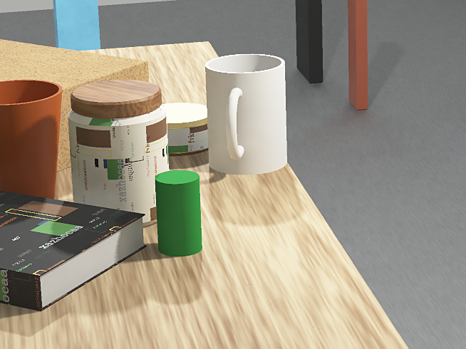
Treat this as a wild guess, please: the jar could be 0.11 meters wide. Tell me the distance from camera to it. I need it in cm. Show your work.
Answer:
True size ≈ 8.6 cm
Endpoints: (71, 155), (167, 151)
Size in pixels = √((167 − 71)² + (155 − 151)²) = 96 px
Focal length ≈ 1540 px
Distance from the camera = focal length × true size / size in pixels = 1540 × 8.6 / 96 = 138.0 cm
